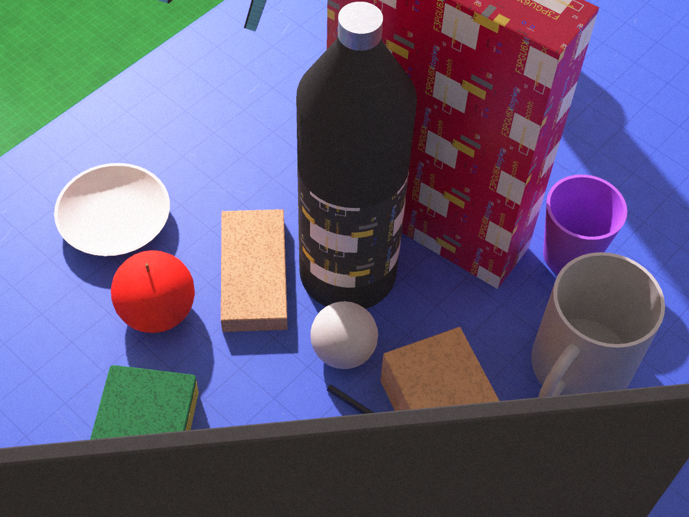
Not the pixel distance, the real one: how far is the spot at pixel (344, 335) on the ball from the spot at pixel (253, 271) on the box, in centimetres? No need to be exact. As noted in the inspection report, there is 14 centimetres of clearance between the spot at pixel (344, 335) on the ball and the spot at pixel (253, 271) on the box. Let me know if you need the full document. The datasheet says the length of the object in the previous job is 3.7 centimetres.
14 centimetres
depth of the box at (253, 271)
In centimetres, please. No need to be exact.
115 centimetres
